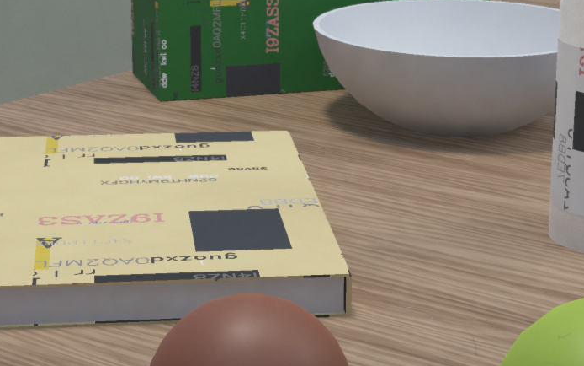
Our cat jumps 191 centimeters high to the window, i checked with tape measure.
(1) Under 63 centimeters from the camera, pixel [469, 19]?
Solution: No
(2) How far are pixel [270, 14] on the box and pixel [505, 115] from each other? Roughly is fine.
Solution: 16 centimeters
